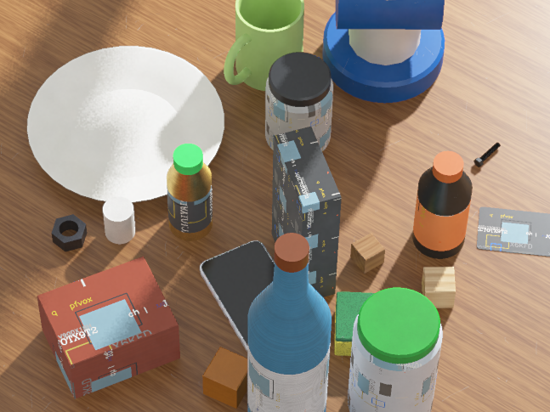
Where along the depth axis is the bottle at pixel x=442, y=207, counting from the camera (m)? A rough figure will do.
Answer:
~2 meters
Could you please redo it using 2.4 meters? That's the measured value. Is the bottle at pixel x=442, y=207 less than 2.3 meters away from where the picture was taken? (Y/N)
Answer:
N
